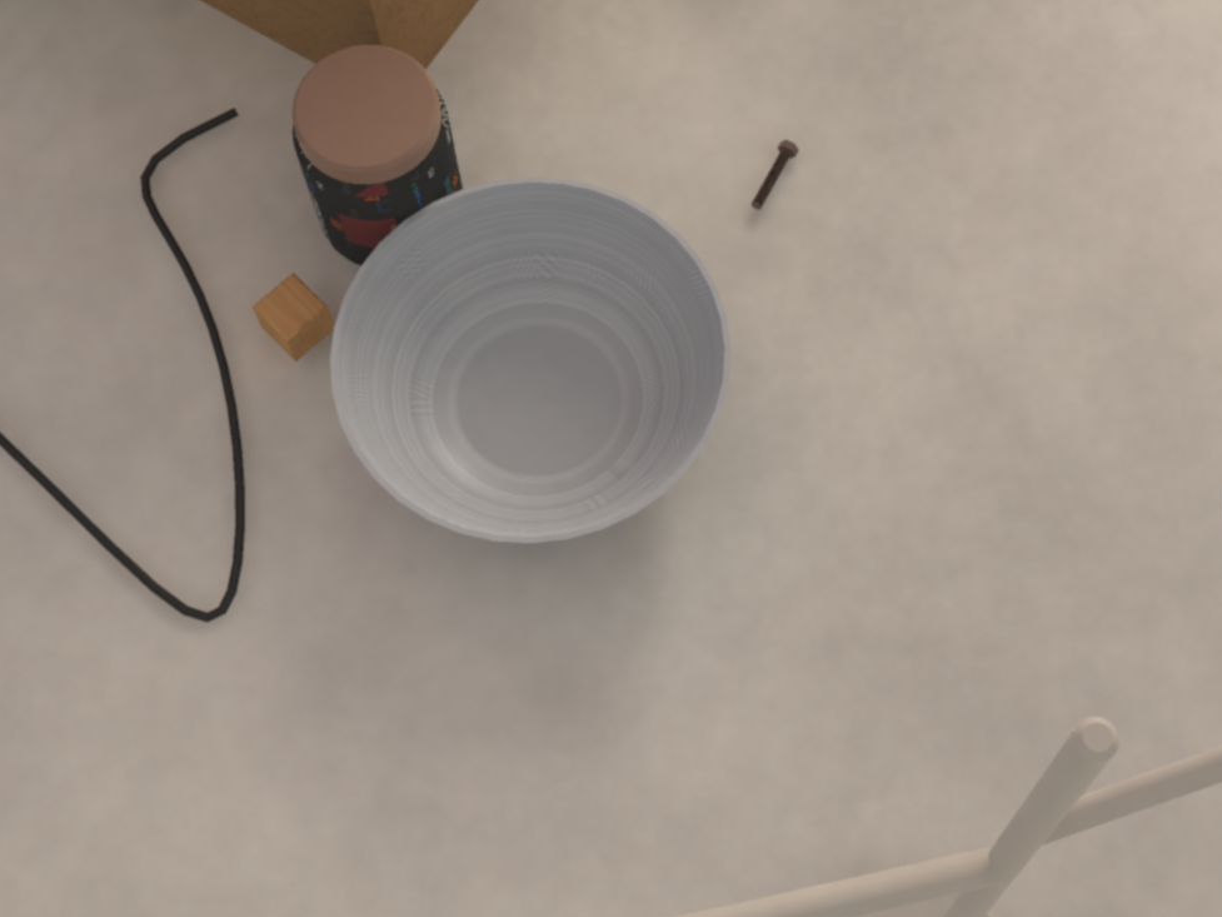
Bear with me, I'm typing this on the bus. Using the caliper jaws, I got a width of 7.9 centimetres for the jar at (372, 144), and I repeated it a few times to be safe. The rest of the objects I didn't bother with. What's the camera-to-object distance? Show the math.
Actual size = 7.9 cm (as stated)
Edges: (303, 174), (449, 123)
Apparent size = √((449 - 303)² + (174 - 123)²) = 155 px
Focal length ≈ 2100 px
Depth = focal length · actual size / apparent size = 2100 · 7.9 / 155 = 107.0 cm
